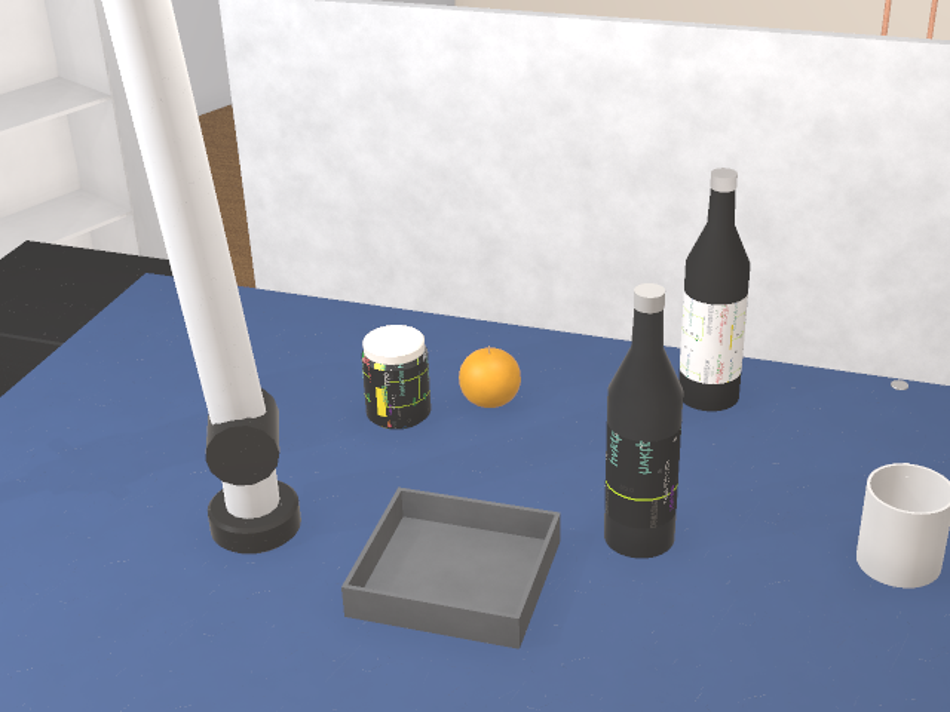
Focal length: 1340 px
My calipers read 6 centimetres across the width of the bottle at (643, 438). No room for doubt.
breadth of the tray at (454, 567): 16 centimetres.
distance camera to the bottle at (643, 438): 110 centimetres.
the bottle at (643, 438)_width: 6 centimetres.
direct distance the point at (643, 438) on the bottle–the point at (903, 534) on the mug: 23 centimetres.
